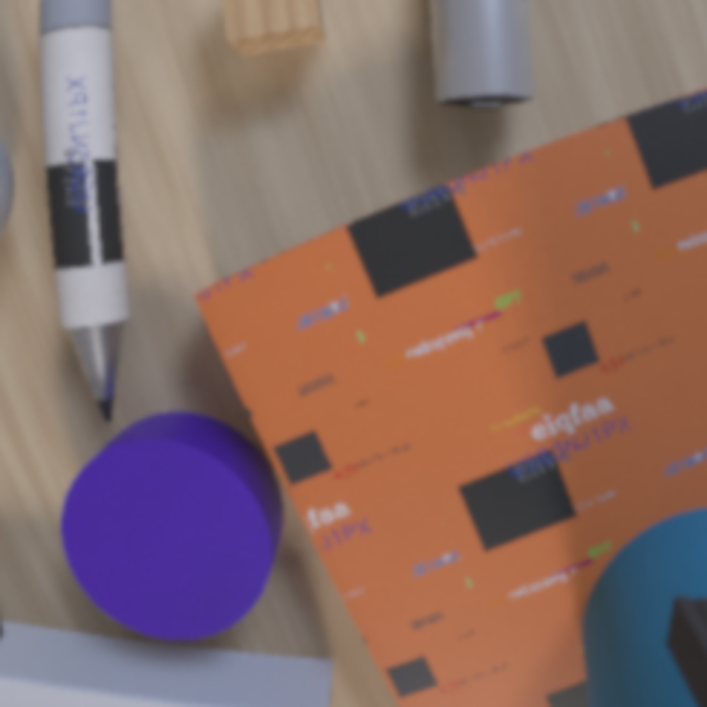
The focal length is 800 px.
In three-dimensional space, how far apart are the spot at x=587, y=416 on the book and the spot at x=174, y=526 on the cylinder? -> 94 mm
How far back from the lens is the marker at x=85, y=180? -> 165 mm
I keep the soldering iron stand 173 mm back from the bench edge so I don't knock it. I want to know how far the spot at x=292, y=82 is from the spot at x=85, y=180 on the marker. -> 51 mm
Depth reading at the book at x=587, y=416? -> 163 mm
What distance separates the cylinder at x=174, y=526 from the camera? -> 174 mm
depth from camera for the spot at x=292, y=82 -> 175 mm
